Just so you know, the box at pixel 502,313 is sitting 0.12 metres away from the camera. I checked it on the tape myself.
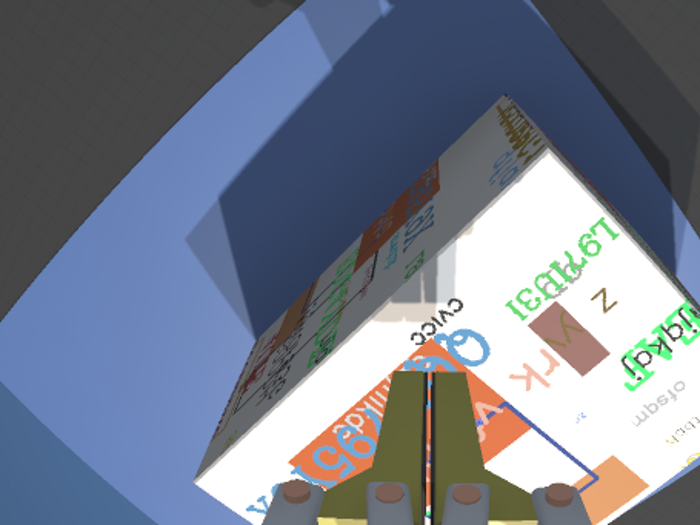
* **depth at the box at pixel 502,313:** 0.12 metres
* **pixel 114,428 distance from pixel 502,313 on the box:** 0.167 metres
